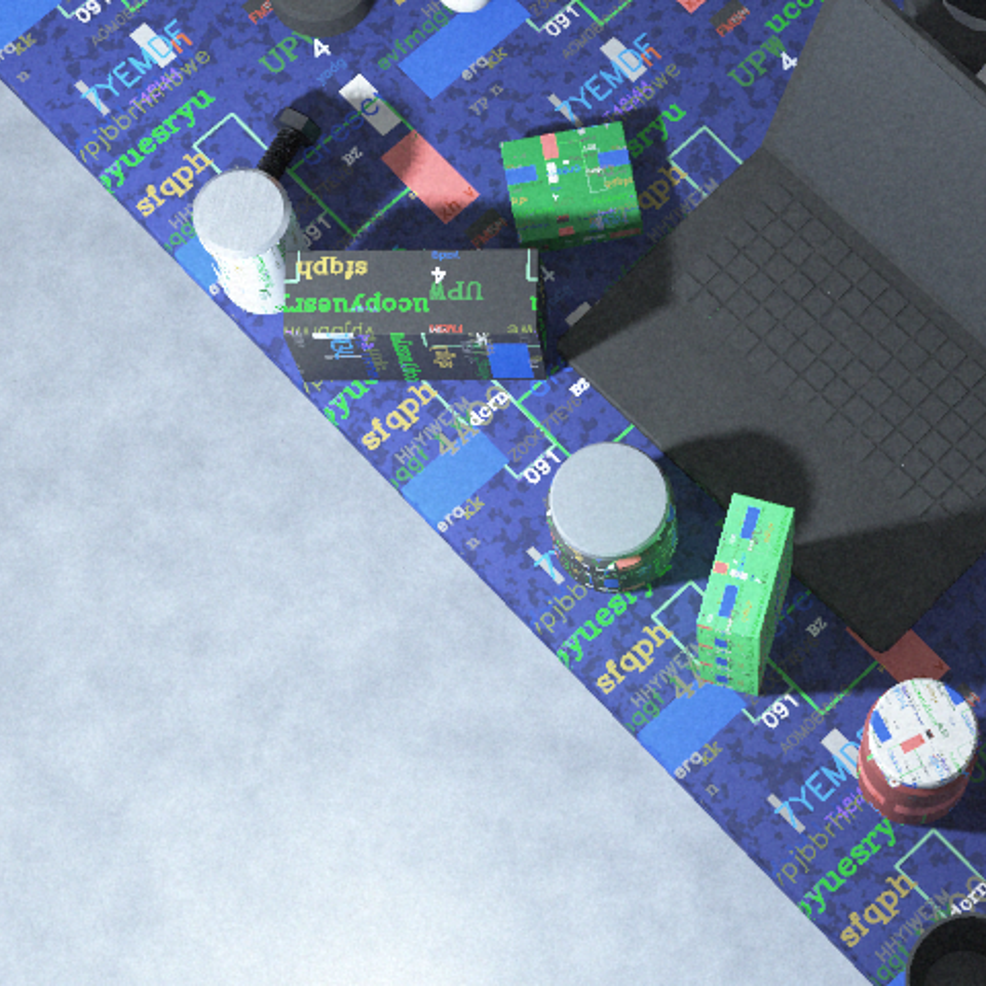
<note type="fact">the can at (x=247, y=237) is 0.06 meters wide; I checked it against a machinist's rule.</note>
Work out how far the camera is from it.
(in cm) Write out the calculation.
Actual size = 6.0 cm (from the question)
Edge pixels: (212, 260), (296, 221)
Apparent size = √((296 − 212)² + (260 − 221)²) = 93 px
Focal length ≈ 2980 px
Distance from the camera = focal length × actual size ÷ apparent size = 2980 × 6.0 ÷ 93 = 192.3 cm
